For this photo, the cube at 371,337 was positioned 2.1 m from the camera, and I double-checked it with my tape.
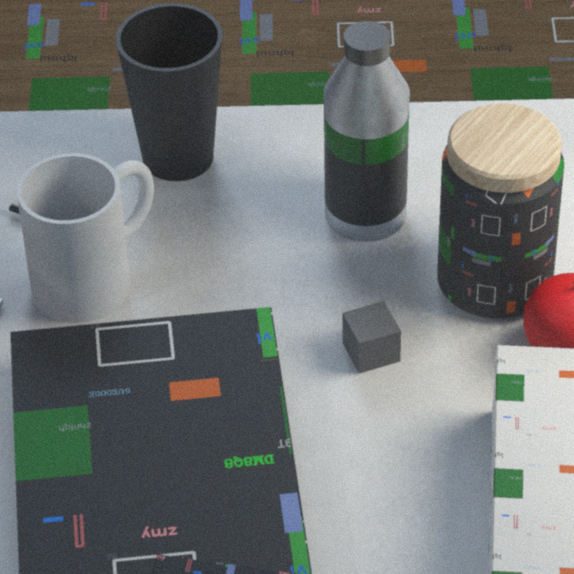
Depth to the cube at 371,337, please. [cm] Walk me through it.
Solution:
Distance from the camera = 210.0 cm (given)
No estimate is needed, so the answer is 210.0 cm.
